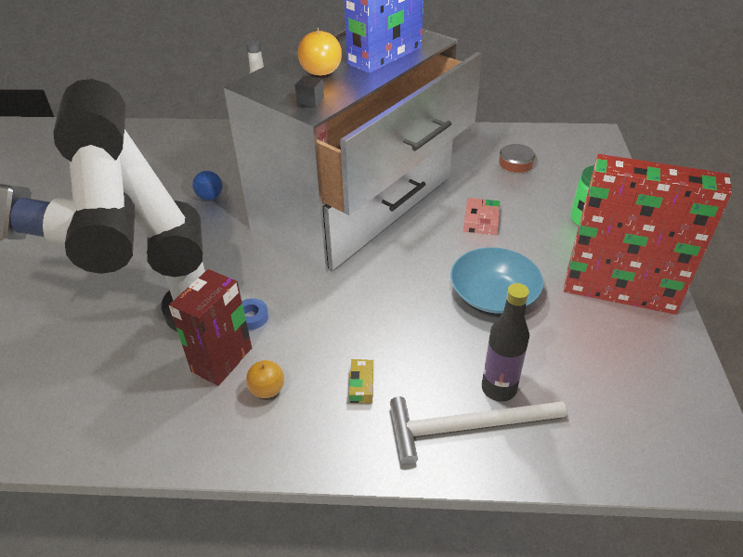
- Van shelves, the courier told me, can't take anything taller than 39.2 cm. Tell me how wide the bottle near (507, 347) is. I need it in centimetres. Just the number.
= 5.7
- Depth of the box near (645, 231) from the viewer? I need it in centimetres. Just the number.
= 111.1
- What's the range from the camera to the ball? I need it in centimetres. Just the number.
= 144.6
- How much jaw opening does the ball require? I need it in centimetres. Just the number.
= 6.5
